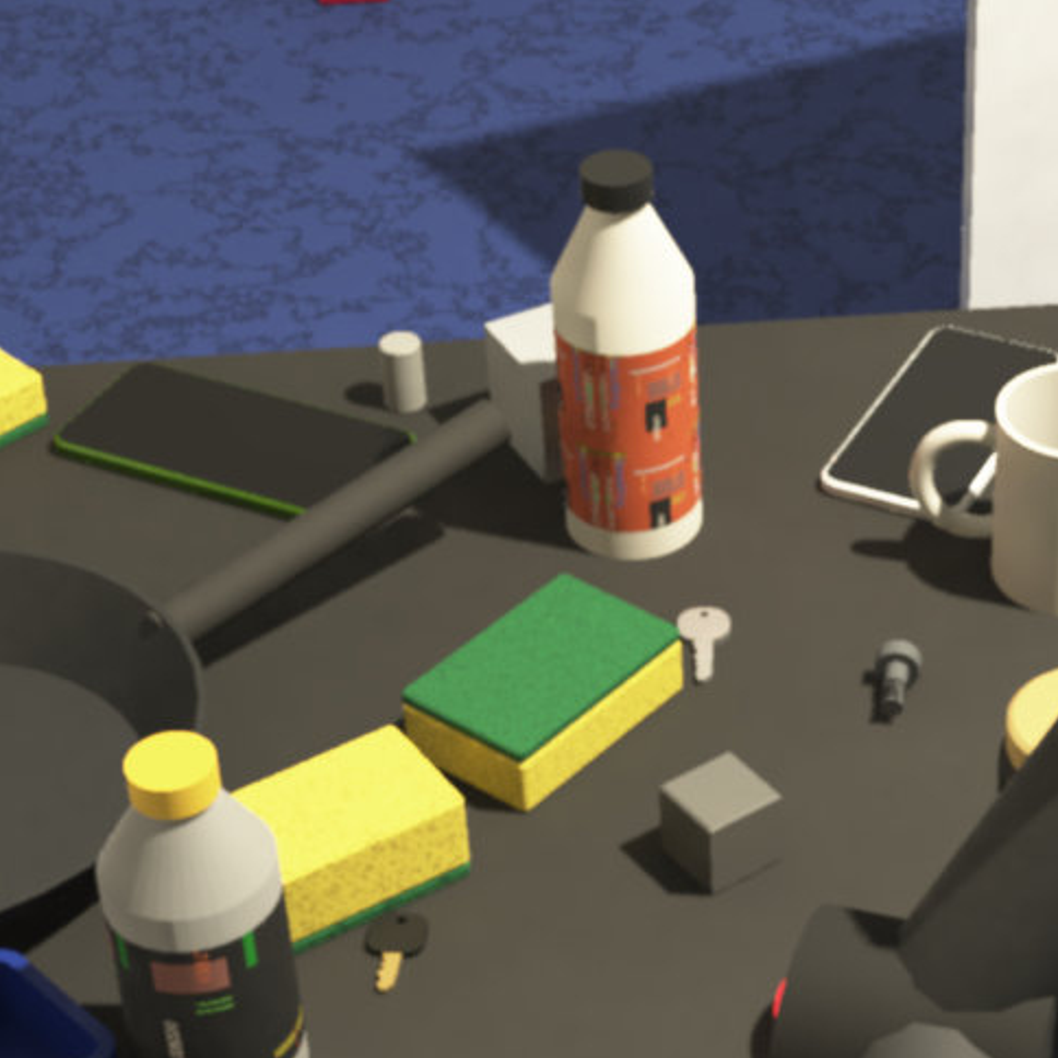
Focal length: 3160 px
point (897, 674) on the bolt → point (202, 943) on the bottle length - 34.5 centimeters
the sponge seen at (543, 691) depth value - 127.2 centimeters
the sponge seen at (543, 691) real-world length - 10.6 centimeters
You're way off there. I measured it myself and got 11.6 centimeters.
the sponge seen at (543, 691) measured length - 11.6 centimeters
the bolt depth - 143.3 centimeters
